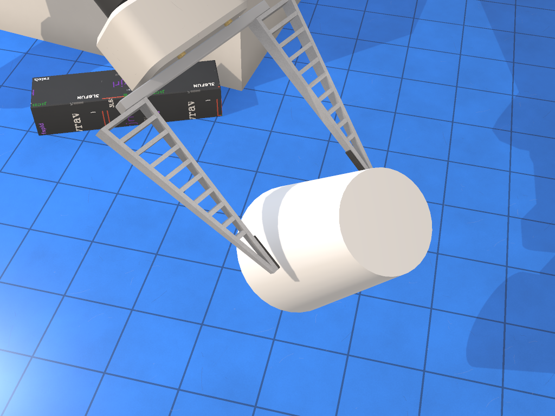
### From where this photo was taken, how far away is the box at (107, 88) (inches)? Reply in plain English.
The camera is separated from the box at (107, 88) by 28.9 in.

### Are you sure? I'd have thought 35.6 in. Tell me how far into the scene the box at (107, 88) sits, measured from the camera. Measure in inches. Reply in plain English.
The camera sees the box at (107, 88) at a depth of 28.9 in.

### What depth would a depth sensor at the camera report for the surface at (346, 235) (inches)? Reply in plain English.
Along the camera's viewing axis, the surface at (346, 235) is 14.2 in out.

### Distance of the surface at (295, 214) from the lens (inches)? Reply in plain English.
The surface at (295, 214) is at a depth of 15.6 in.

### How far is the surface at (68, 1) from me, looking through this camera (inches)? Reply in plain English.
The range from the camera to the surface at (68, 1) is 31.2 in.

